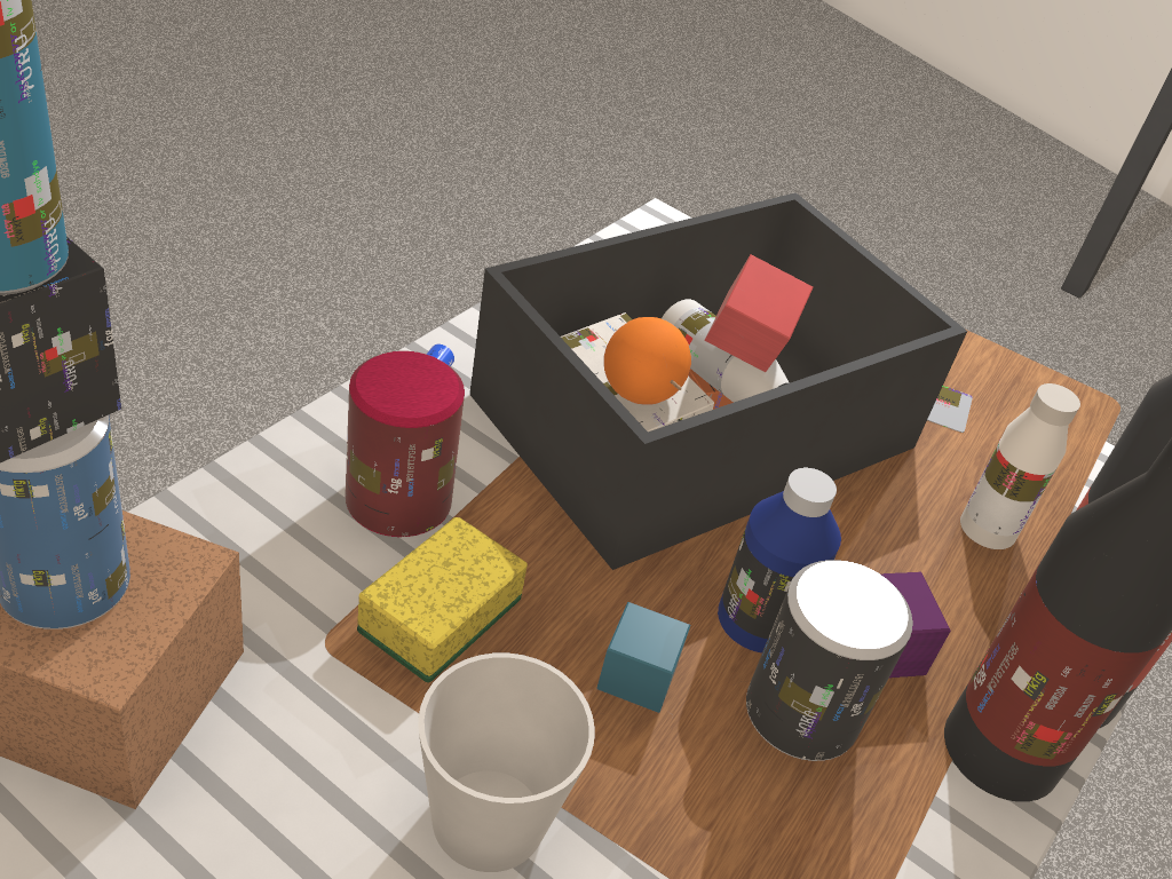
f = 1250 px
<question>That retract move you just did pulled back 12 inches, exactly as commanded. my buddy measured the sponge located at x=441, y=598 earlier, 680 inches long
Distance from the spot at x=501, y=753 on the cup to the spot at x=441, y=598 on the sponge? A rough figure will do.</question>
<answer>4 inches</answer>
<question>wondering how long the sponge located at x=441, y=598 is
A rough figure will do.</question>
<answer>That 680 inches doesn't fit this picture. I'd estimate 4 inches.</answer>
